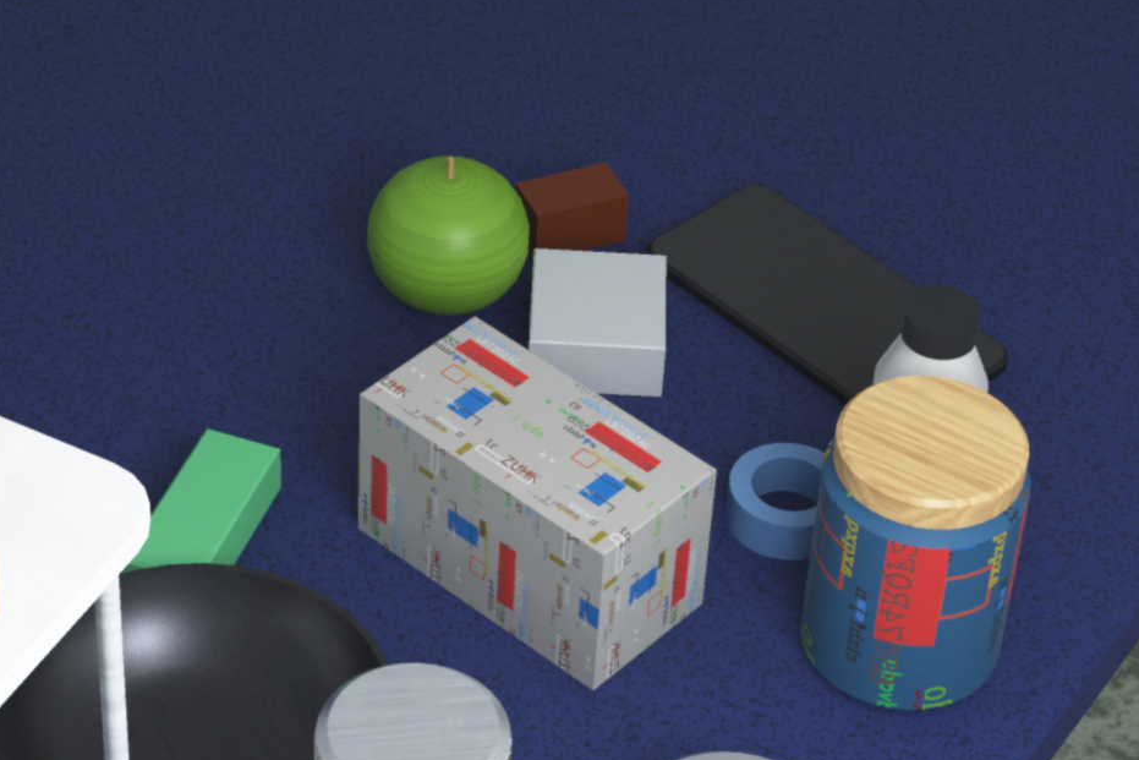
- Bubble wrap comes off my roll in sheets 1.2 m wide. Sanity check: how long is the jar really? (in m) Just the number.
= 0.13
